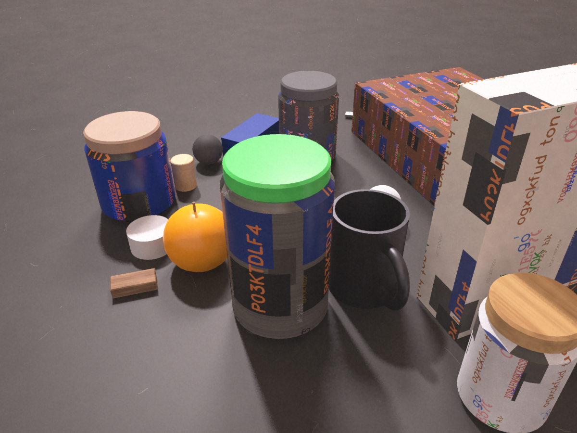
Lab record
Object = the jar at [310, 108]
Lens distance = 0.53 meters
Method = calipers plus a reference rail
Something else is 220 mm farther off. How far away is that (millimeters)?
750

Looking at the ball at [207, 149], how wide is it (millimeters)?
34

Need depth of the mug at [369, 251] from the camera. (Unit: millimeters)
359

